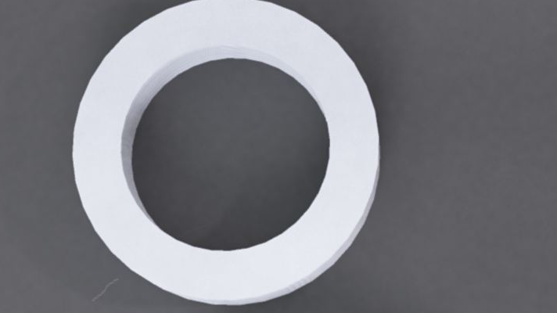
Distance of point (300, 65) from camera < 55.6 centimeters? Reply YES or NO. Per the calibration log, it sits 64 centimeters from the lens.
NO
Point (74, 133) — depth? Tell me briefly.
The depth of point (74, 133) is 64.3 centimeters.
